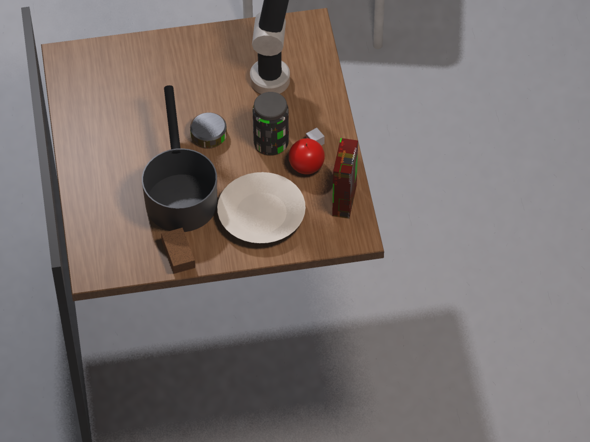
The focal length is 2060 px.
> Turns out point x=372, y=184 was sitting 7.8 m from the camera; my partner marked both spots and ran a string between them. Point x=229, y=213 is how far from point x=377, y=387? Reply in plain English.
Straight line: 1.2 m.
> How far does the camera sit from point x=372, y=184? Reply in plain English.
It's 7.8 m away.
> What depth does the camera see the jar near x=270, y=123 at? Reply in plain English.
That's 6.38 m.
